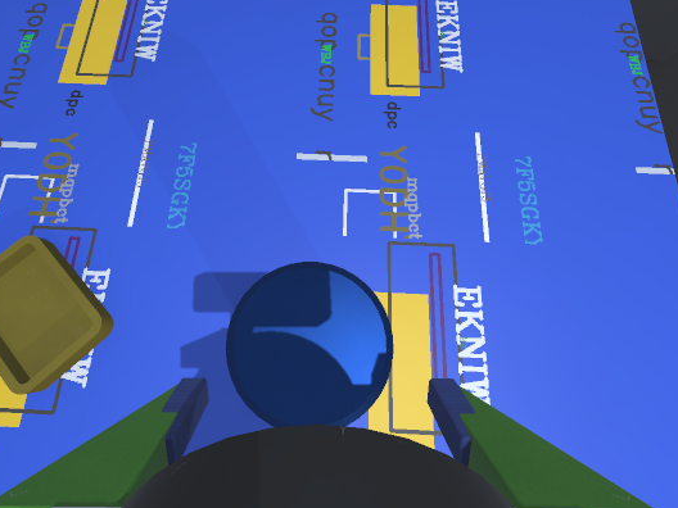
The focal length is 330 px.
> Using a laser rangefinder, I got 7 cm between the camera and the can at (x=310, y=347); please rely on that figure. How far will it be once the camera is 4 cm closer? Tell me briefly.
That comes to 3 cm.
